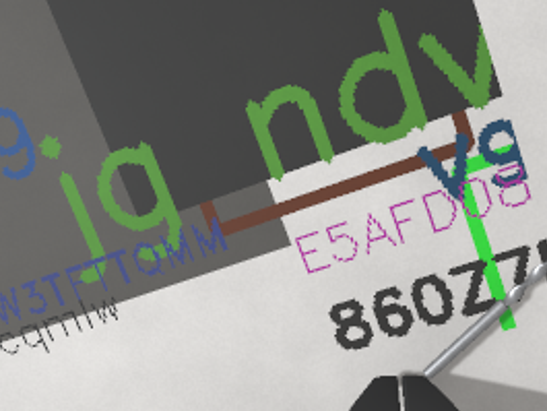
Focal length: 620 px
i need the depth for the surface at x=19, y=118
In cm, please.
Around 16.4 centimetres

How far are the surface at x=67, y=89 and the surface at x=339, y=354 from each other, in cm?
Around 9.3 centimetres

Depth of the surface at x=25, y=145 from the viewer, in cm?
Around 16.4 centimetres

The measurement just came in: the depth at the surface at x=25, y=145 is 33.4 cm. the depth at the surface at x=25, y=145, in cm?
33.4 centimetres

